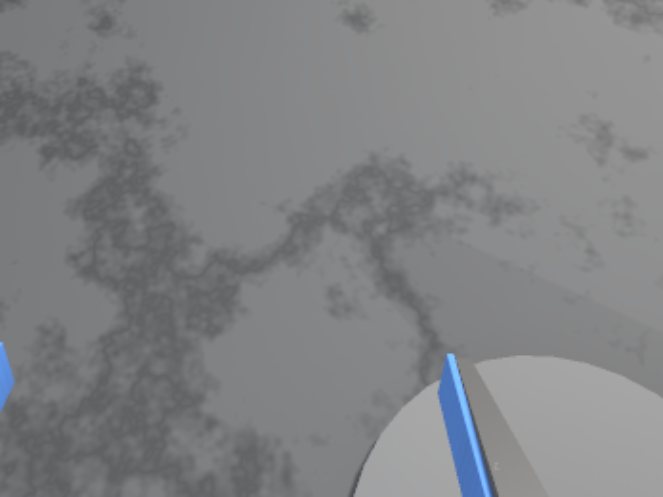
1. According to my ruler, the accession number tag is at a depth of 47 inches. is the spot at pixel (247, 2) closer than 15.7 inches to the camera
yes
